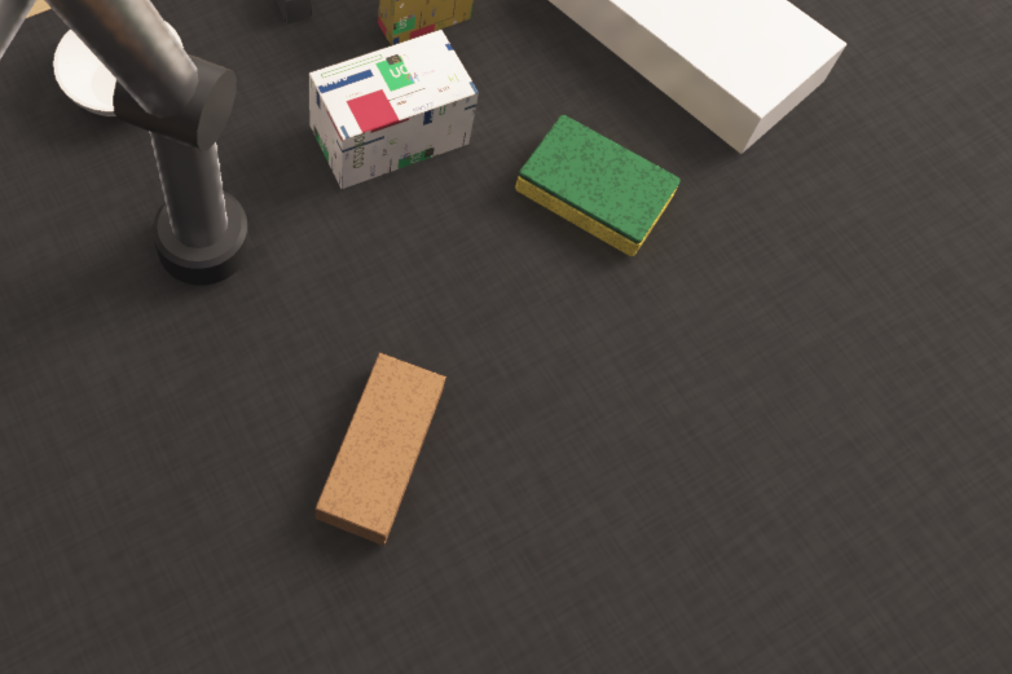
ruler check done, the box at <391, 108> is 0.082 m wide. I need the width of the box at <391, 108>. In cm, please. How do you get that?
Physical size: about 8.2 cm (given)
So the width is 8.2 cm.
